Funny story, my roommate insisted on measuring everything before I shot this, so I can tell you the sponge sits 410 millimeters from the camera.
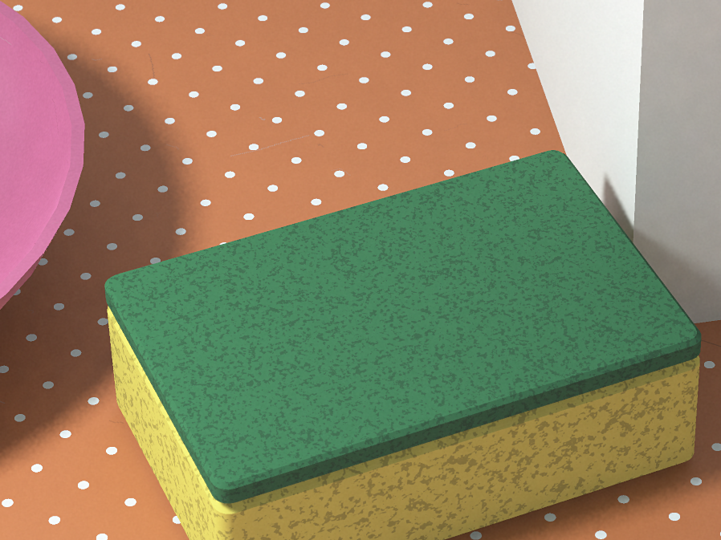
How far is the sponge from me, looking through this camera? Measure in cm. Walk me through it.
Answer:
Depth = 41.0 cm (given)
Answer: 41.0 cm
